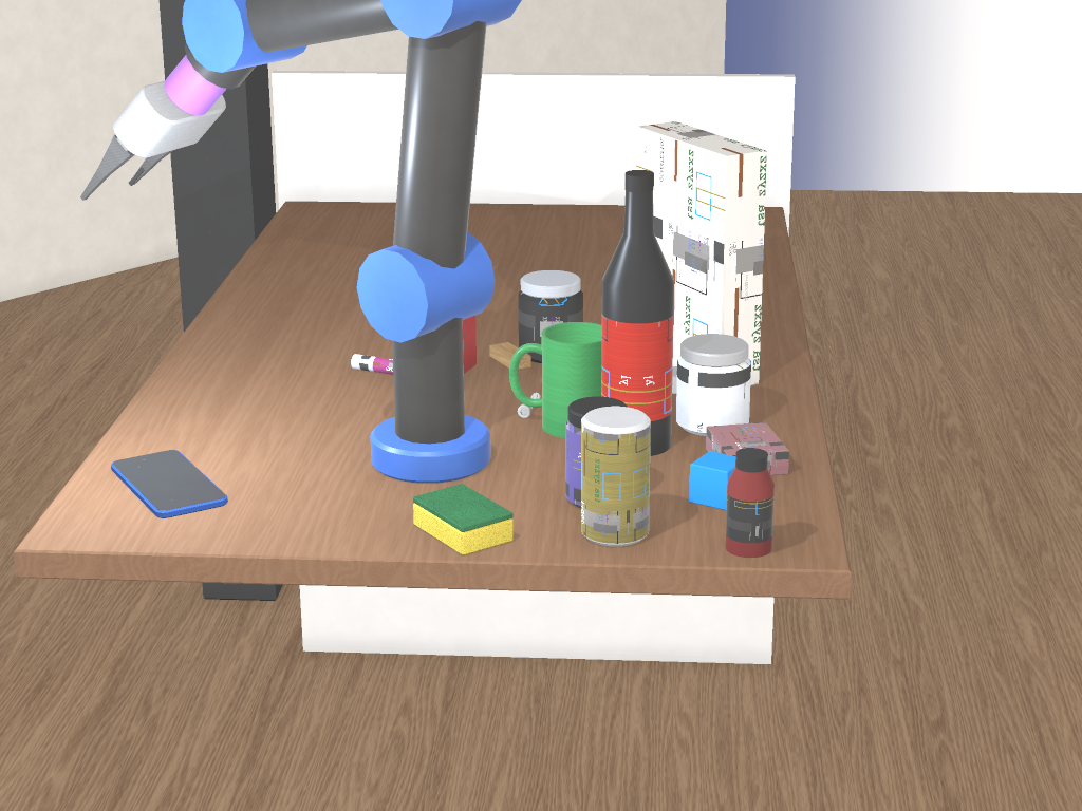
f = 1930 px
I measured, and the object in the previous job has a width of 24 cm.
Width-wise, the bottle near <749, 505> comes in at 4 cm.
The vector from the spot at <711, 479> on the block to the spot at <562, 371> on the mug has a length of 25 cm.
